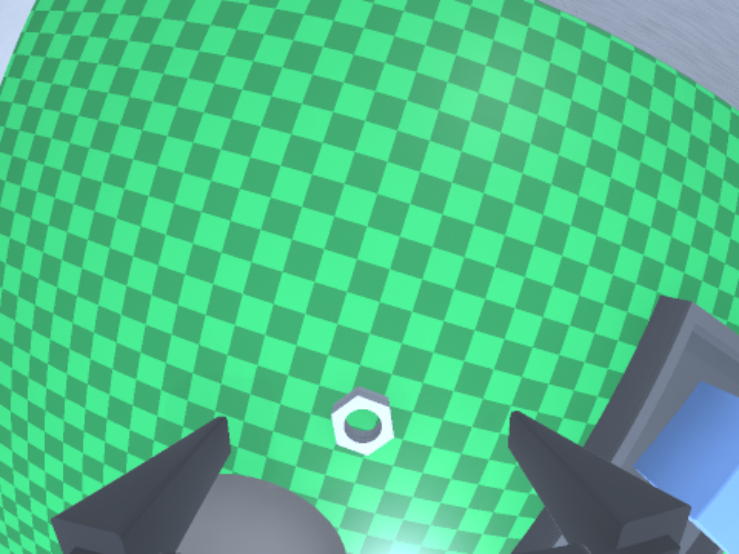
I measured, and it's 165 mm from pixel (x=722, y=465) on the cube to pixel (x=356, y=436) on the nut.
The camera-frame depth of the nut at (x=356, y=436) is 182 mm.
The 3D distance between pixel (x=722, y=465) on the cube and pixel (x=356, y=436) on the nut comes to 165 mm.
